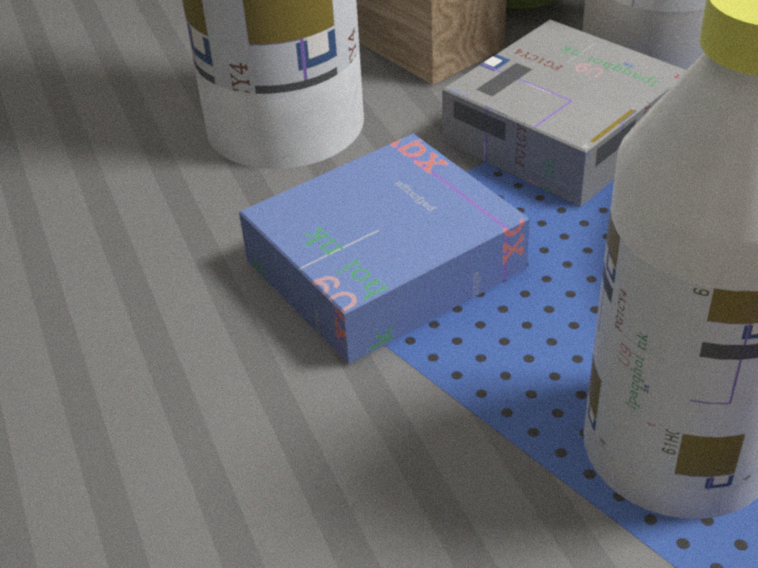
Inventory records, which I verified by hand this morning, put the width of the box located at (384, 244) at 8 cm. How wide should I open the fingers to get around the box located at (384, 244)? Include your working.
Actual span ≈ 8.0 cm, as given
There's nothing to calculate: the width is 8.0 cm.
